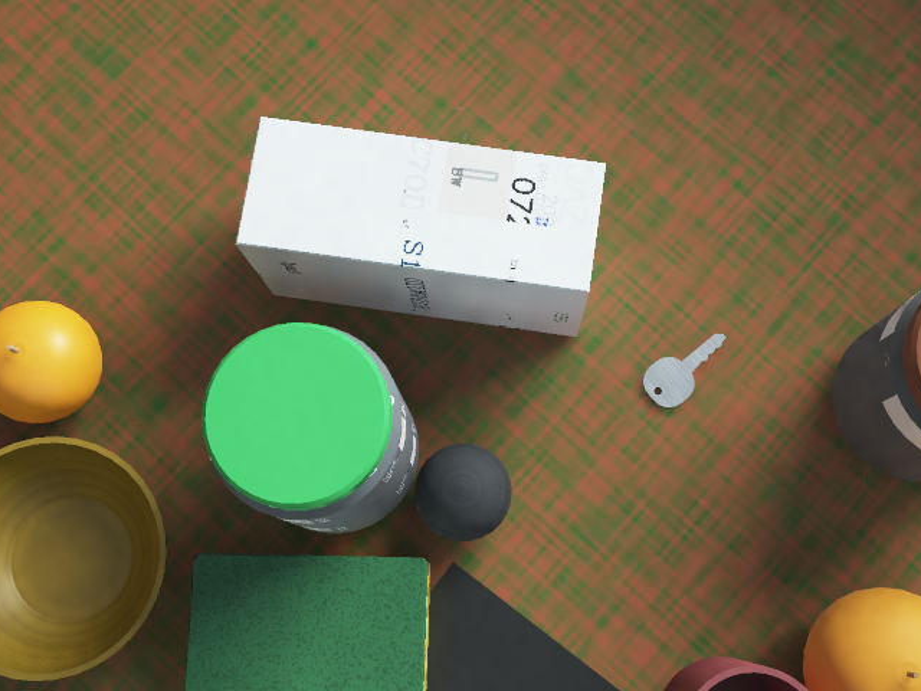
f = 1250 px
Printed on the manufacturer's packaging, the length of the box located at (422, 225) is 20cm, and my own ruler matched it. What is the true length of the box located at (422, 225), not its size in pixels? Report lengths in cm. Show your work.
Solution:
Physical size = 20.0 cm, as given
Answer: 20.0 cm
